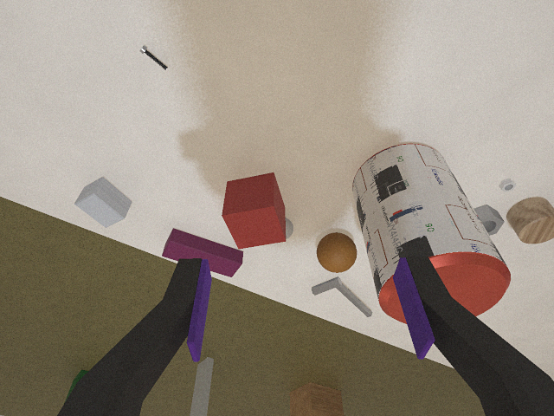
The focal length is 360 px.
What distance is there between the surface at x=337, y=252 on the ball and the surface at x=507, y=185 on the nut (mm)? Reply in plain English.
About 146 mm, straight-line.

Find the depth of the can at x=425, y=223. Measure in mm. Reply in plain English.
I'd estimate 203 mm.

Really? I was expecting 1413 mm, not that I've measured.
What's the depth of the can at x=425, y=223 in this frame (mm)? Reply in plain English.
Close to 203 mm.

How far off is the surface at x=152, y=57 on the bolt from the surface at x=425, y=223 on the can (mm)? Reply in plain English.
That's roughly 190 mm.

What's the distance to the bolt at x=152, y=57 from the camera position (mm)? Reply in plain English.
The depth is 216 mm.

